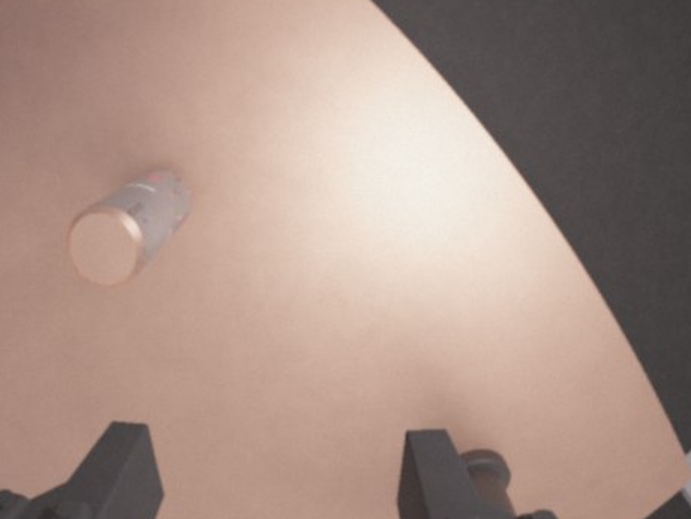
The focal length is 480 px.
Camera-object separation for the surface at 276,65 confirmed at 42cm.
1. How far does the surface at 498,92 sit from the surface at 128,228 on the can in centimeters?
Straight line: 130.8cm.
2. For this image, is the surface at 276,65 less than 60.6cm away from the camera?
yes
